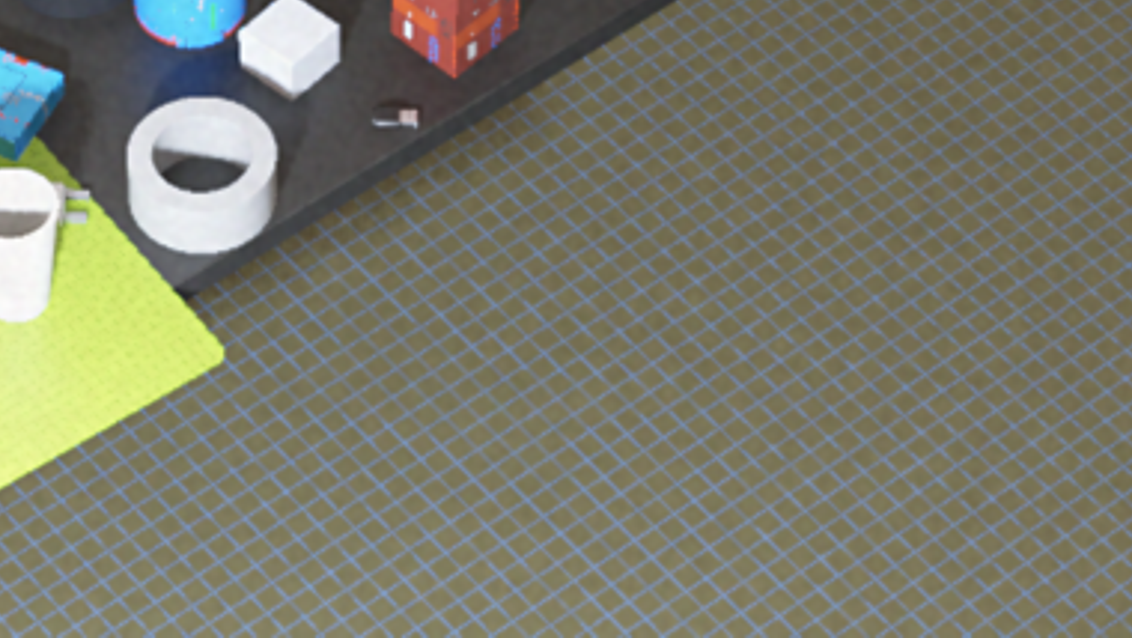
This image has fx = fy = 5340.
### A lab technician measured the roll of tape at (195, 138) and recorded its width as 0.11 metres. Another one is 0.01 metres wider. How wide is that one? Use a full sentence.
That comes to 0.12 metres.

